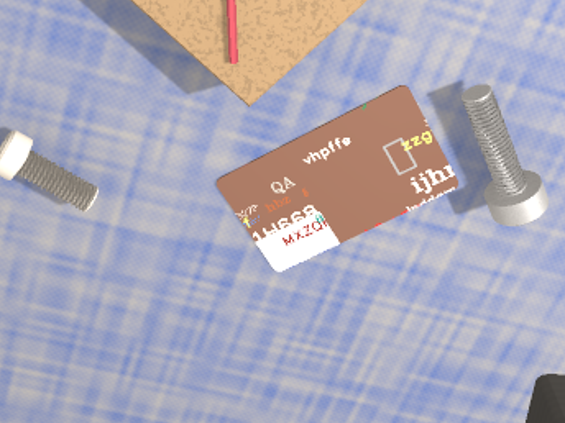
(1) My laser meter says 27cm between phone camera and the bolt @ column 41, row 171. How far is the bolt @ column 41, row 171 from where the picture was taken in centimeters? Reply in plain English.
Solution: Relative to the camera, the bolt @ column 41, row 171 sits at a depth of 27 centimeters.
